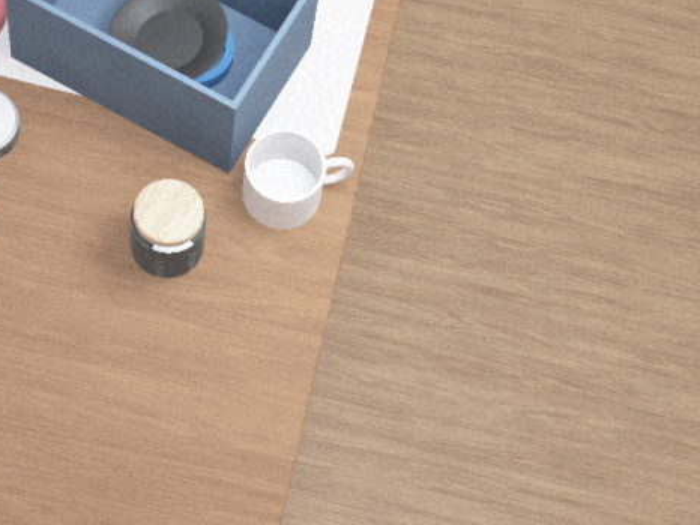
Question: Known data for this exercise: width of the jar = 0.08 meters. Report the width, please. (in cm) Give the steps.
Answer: True span ≈ 8.0 cm, as given
There's nothing to calculate: the width is 8.0 cm.
